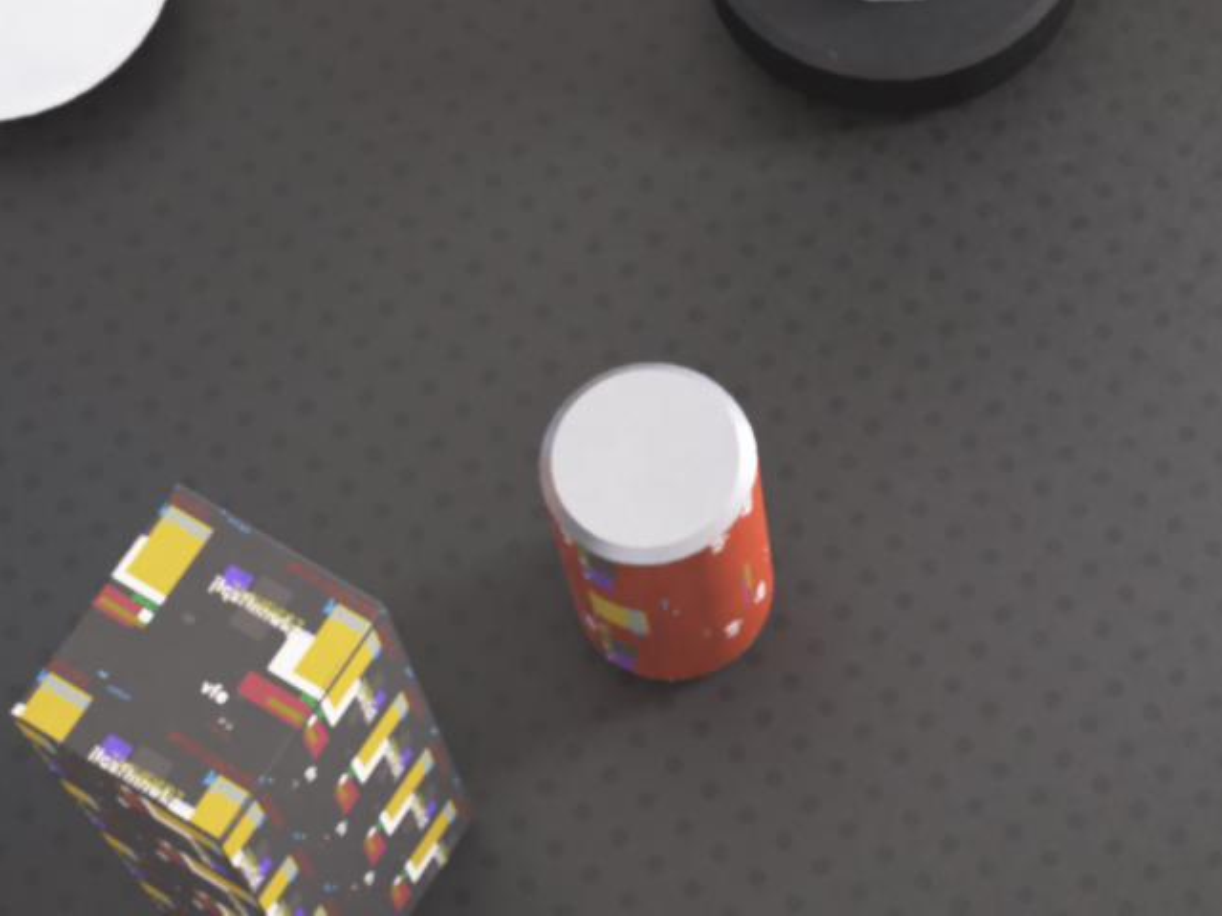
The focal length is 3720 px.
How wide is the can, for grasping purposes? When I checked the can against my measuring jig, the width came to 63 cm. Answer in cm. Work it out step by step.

63 cm can't be right, so I'll go by the picture.
Depth ≈ 113.3 cm
Edge pixels: (558, 547), (760, 496)
Apparent size = √((760 - 558)² + (547 - 496)²) = 208 px
True size = depth × apparent size / focal length = 113.3 × 208 / 3720 = 6.3 cm
